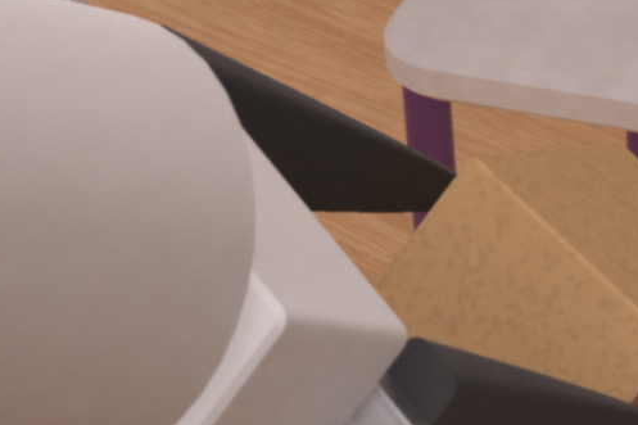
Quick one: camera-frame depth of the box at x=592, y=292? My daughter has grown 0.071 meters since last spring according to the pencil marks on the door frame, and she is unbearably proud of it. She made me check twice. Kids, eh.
Roughly 0.602 meters from the viewpoint.
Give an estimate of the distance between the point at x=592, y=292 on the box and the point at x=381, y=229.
They're about 1.919 meters apart.
